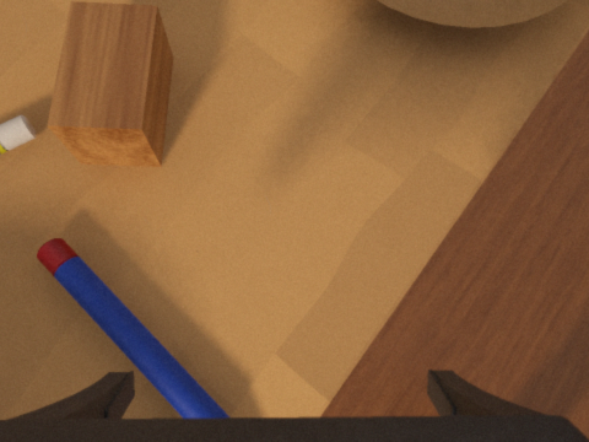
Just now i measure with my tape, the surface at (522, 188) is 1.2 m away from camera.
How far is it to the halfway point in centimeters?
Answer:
60cm.
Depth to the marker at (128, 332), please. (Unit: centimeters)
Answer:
21.5cm.
